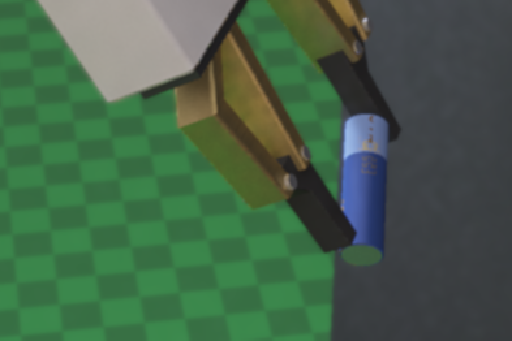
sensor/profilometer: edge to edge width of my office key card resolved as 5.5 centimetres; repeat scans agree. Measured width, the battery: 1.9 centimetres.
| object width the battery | 1.9 centimetres |
